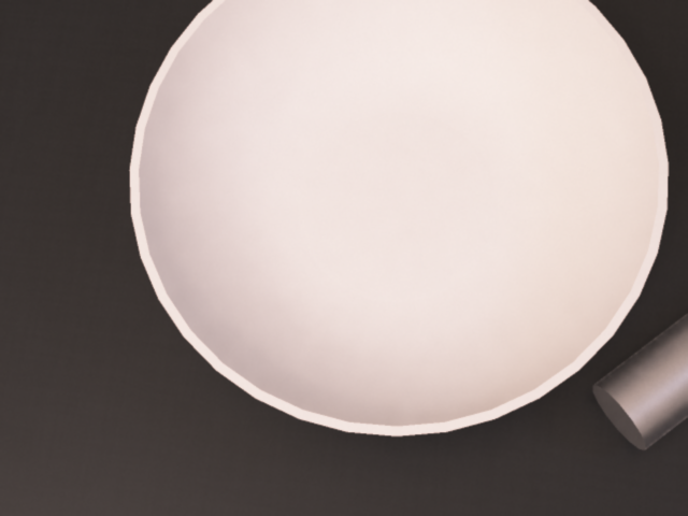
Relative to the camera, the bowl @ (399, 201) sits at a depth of 448 mm.
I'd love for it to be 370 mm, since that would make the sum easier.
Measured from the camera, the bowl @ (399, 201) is 448 mm away.
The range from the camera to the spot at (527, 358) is 410 mm.
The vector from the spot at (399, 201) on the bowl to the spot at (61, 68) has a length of 141 mm.
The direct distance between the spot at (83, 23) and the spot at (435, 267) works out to 168 mm.
